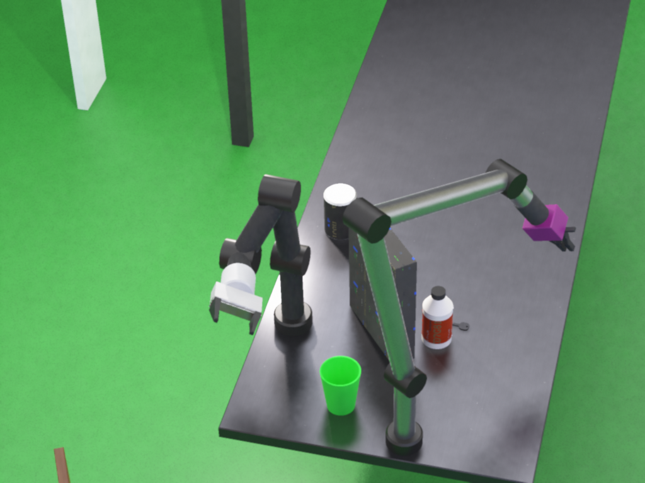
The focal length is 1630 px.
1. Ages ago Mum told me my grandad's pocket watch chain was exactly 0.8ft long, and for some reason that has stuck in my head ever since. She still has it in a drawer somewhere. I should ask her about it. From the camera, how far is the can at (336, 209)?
It's about 11.8ft away.
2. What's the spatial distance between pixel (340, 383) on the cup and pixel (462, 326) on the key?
Close to 1.1ft.
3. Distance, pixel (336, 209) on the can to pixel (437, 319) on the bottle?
The distance is about 1.3ft.
